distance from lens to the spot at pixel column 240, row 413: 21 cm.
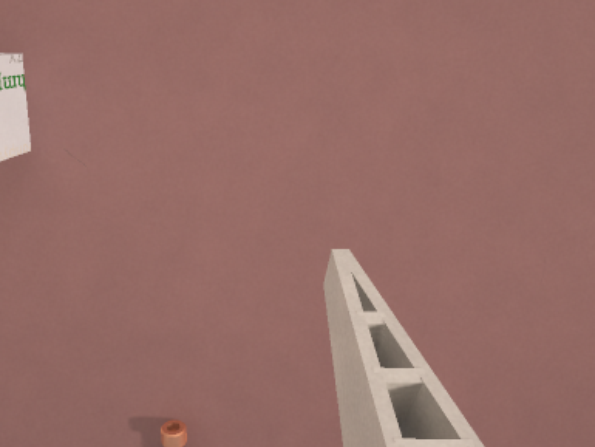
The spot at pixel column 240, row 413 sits 21 cm from the camera.
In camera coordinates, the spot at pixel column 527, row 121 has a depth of 16.2 cm.
